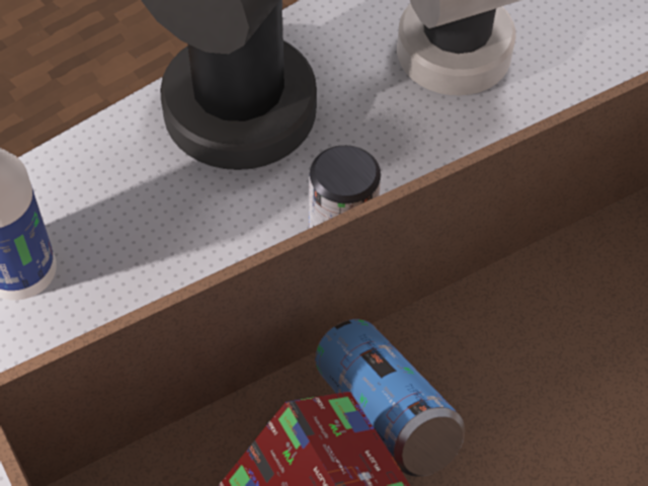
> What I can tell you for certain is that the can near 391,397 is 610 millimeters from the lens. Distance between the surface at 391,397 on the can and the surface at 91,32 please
about 1024 millimeters
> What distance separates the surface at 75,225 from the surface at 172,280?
about 75 millimeters
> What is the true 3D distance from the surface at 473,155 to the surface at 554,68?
about 224 millimeters
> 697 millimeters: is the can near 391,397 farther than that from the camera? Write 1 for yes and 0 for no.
0
